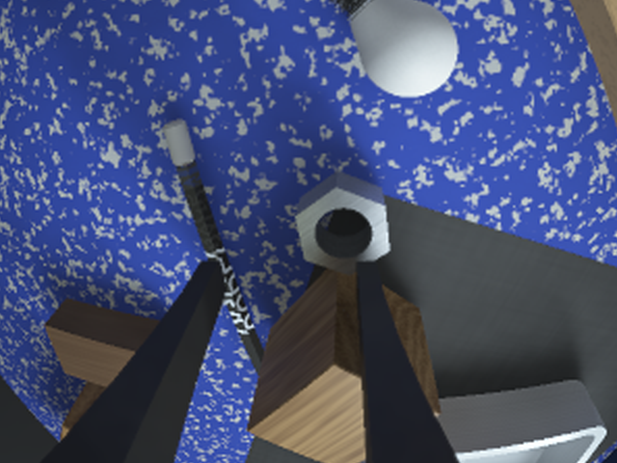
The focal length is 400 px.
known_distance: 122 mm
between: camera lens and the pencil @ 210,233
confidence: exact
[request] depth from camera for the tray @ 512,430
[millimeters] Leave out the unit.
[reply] 139
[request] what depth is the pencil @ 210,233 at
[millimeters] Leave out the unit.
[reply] 122
